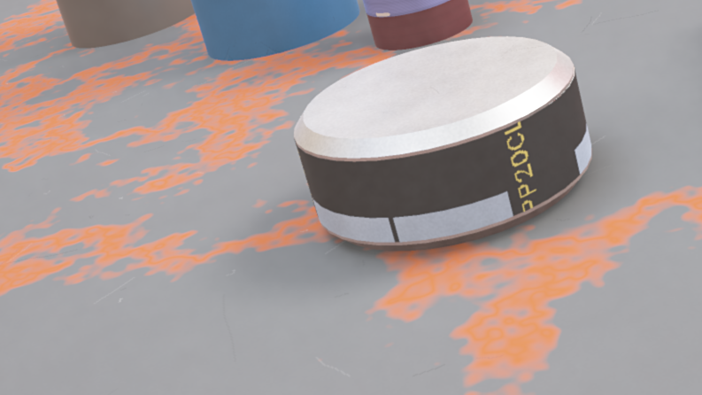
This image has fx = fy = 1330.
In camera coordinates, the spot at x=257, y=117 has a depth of 0.53m.
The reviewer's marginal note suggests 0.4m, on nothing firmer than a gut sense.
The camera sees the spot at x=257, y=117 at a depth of 0.53m.
